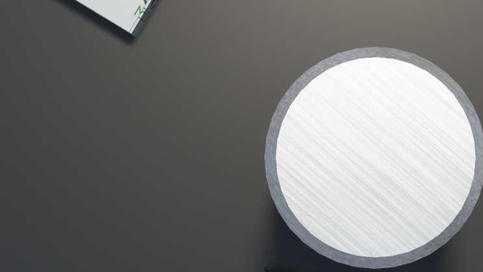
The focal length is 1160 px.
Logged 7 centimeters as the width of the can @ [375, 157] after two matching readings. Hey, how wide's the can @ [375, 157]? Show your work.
Physical size = 7.0 cm (from the question)
So the width is 7.0 cm.
